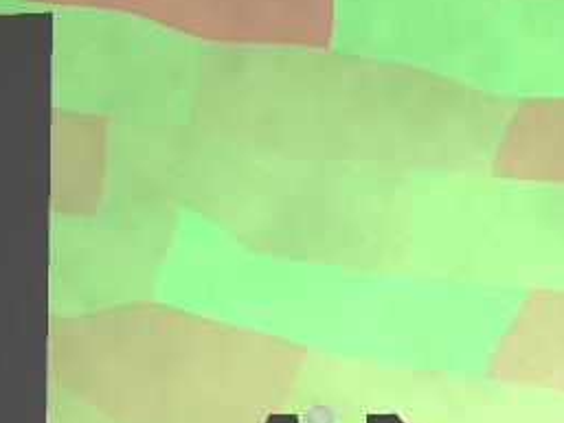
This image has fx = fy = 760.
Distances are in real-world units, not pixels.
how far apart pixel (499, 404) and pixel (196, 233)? Pixel (499, 404) and pixel (196, 233) are 17.6 cm apart.
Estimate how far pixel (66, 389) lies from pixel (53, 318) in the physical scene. Going straight from pixel (53, 318) to pixel (66, 389) covers 3.8 cm.
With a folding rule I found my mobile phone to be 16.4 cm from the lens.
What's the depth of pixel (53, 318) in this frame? The distance between the lens and pixel (53, 318) is 39.4 cm.
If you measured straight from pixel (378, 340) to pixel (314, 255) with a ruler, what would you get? Measured point to point, pixel (378, 340) and pixel (314, 255) are 5.4 cm apart.
